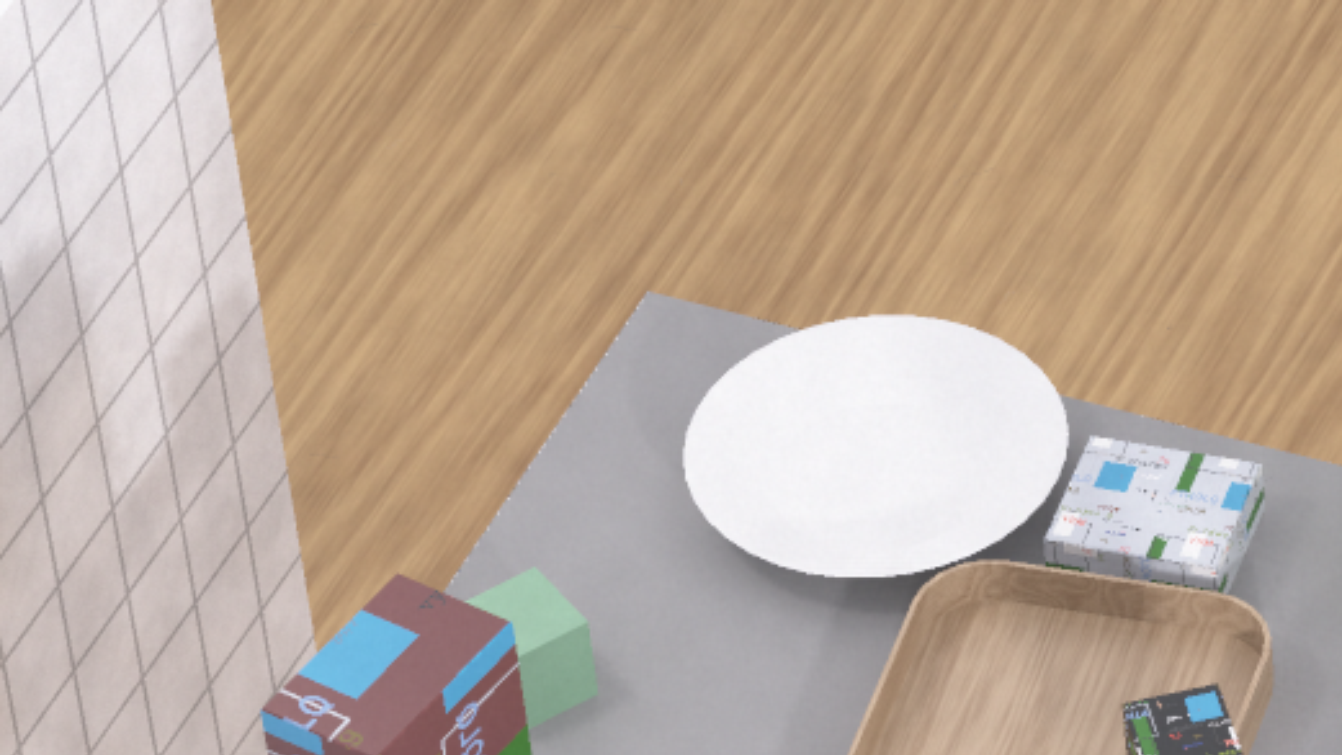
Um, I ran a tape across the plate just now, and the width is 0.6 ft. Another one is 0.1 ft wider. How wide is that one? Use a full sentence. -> It works out to 0.7 ft.
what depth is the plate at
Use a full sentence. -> The camera is separated from the plate by 18.4 ft.
